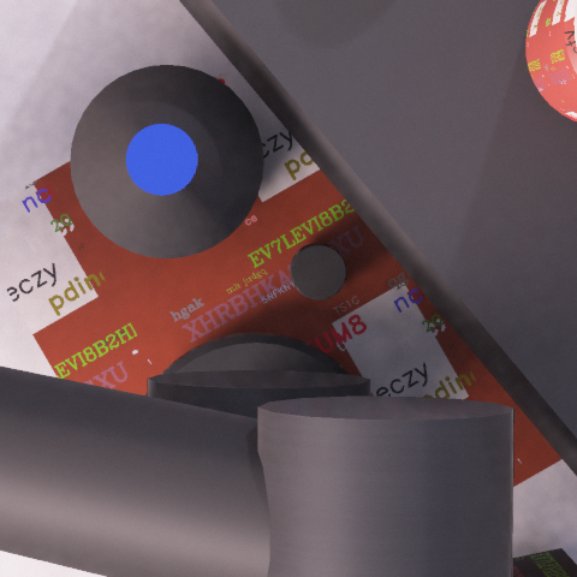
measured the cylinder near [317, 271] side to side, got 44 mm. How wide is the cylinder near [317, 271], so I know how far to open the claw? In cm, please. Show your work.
Real size = 4.4 cm (as stated)
There's nothing to calculate: the width is 4.4 cm.
